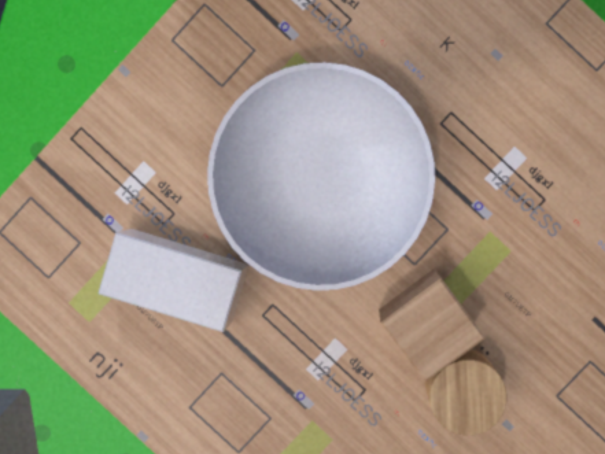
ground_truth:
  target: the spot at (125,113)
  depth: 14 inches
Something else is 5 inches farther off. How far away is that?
19 inches
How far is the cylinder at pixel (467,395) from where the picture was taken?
12.8 inches
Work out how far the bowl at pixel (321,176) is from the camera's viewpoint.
13.6 inches
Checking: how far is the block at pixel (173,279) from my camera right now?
13.2 inches
